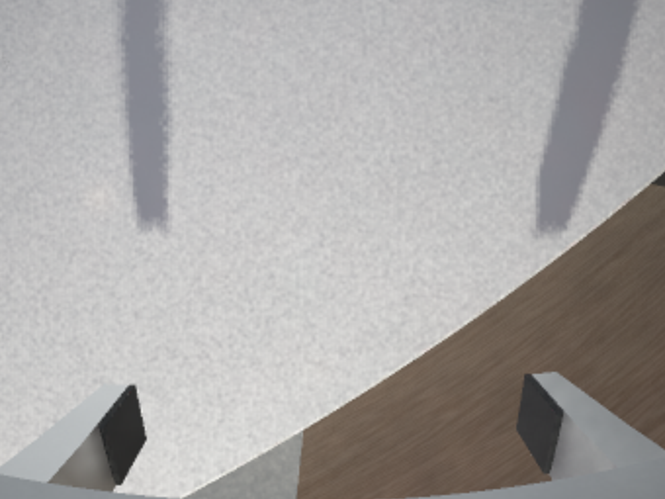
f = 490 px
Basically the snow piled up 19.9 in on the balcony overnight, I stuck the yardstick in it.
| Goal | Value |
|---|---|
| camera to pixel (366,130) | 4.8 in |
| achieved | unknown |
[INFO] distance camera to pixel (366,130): 4.5 in
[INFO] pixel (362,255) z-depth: 4.8 in
